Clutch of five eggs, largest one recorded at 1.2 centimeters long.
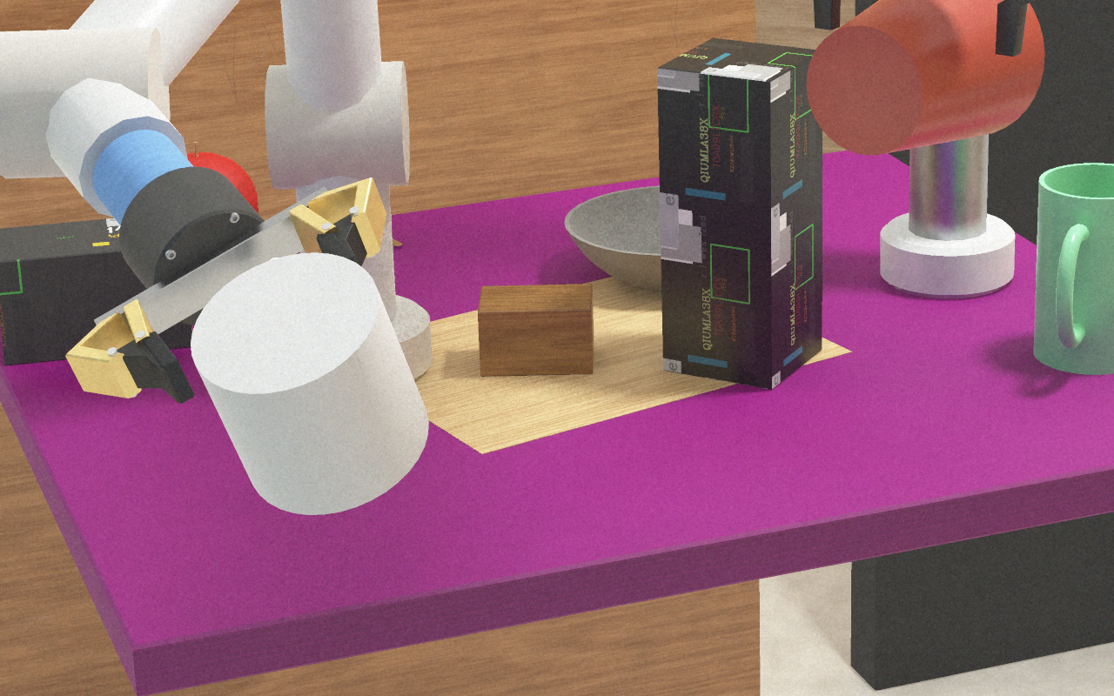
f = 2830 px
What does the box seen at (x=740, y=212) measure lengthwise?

approx. 20.8 centimeters

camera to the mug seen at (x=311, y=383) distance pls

approx. 119.4 centimeters

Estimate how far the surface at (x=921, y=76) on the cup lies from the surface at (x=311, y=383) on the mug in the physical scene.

approx. 33.2 centimeters

